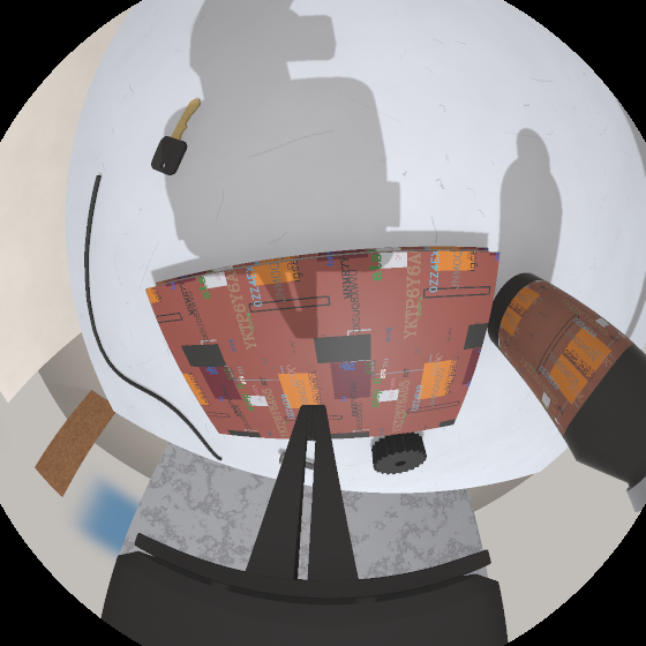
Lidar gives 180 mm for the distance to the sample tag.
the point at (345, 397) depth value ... 150 mm
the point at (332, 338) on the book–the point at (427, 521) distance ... 722 mm
